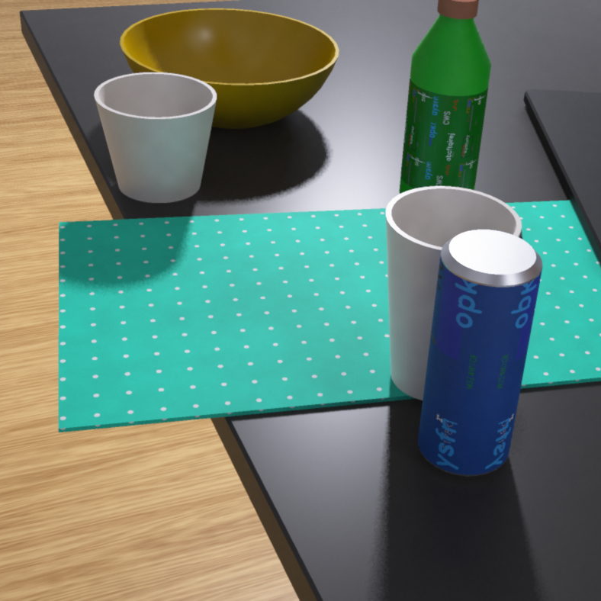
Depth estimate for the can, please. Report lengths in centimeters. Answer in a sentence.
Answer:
The can sits about 56.1 cm away.
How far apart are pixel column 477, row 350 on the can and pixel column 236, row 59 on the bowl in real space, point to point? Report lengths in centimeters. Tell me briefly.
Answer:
Somewhere around 59.2 cm.
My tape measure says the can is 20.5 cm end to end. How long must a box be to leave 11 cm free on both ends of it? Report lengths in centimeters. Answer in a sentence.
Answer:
That comes to 42.5 cm.
